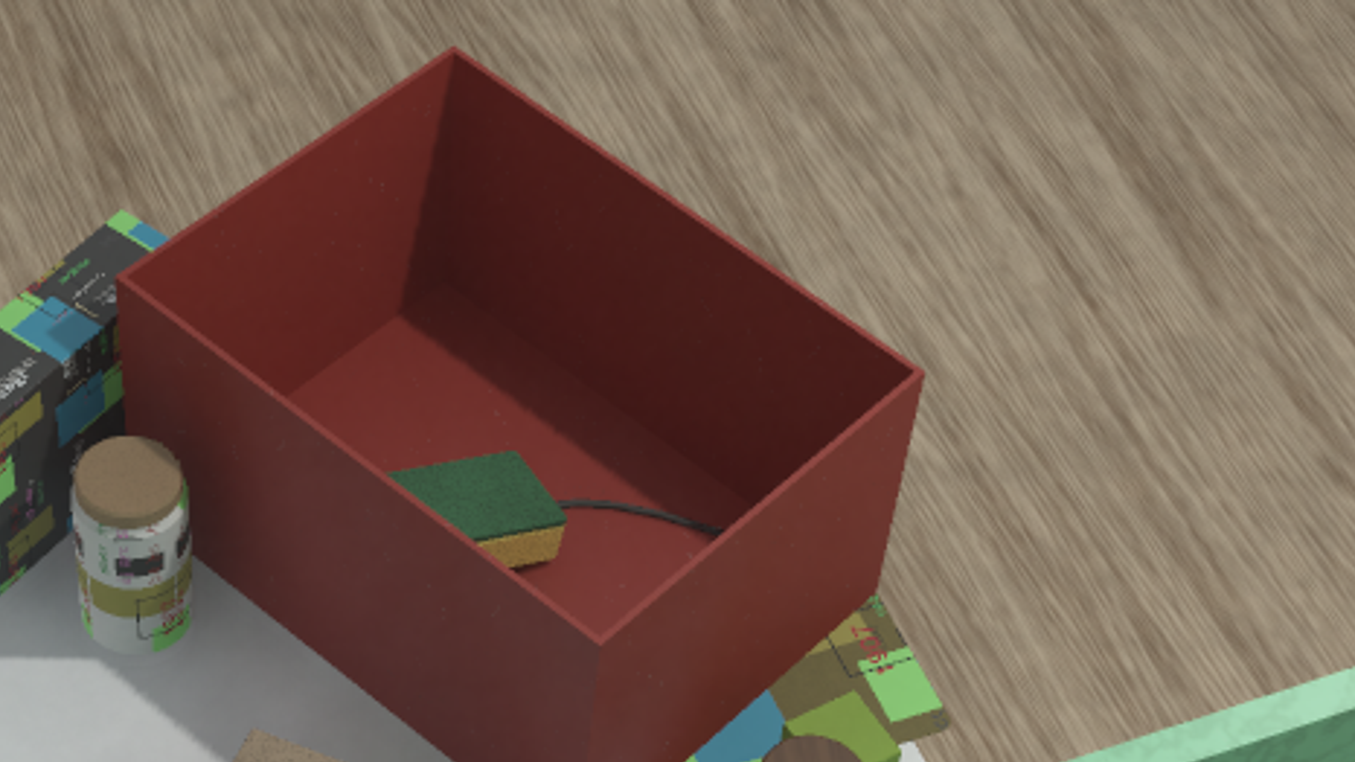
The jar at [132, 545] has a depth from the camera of 200 centimeters.
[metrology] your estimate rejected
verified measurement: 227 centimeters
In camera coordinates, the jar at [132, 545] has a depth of 227 centimeters.
